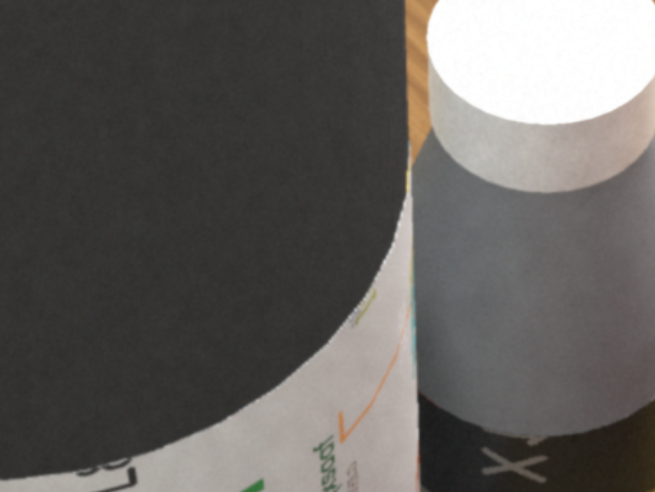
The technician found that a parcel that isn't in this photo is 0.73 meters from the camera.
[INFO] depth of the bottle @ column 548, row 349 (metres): 0.38
